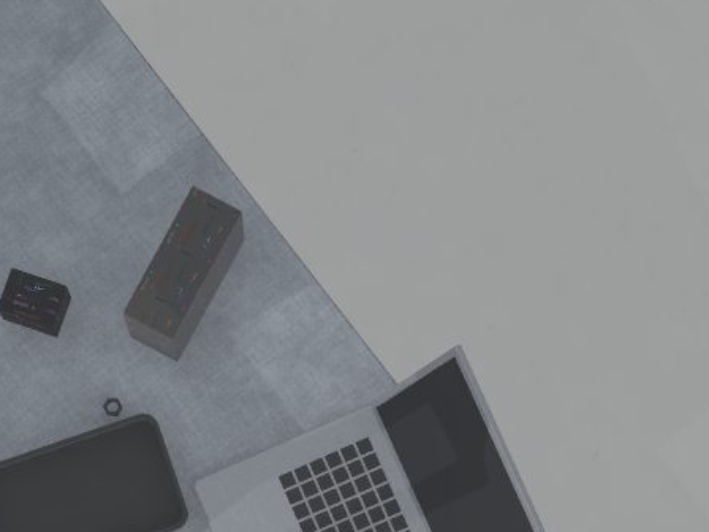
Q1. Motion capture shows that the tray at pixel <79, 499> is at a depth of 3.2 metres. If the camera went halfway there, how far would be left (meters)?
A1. It works out to 1.6 metres.

